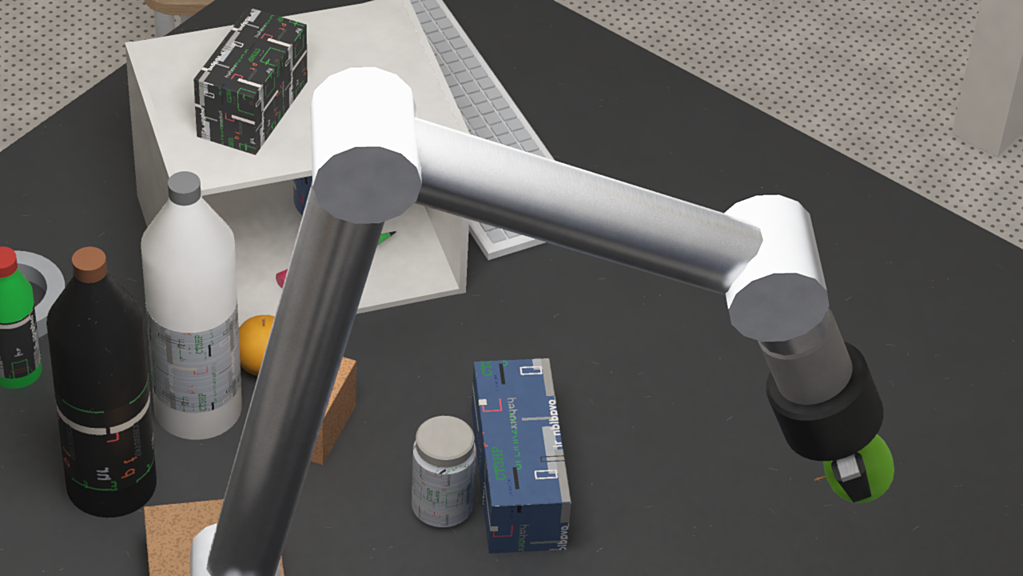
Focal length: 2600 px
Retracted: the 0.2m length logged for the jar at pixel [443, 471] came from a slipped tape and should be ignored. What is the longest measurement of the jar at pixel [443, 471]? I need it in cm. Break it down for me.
Depth ≈ 249.8 cm
Endpoints: (441, 527), (446, 416)
Size in pixels = sqrt((446 - 441)^2 + (527 - 416)^2) = 111 px
Real size = depth * size in pixels / focal length = 249.8 * 111 / 2600 = 10.7 cm
